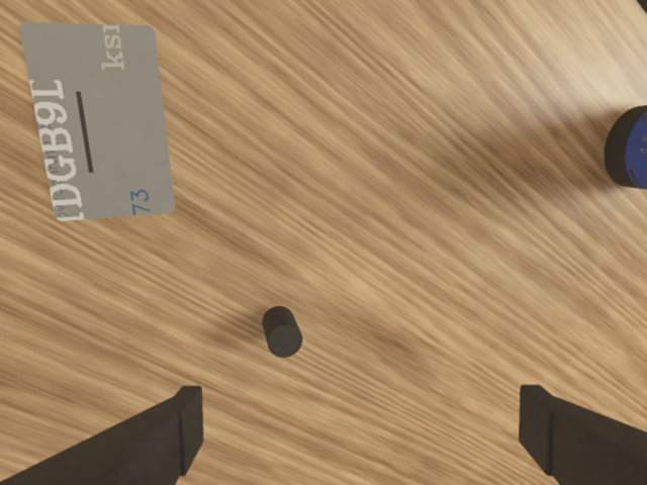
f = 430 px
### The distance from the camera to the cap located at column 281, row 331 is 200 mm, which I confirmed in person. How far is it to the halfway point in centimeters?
That comes to 10 centimeters.

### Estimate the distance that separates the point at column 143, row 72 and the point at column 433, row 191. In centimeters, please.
Straight line: 15 centimeters.

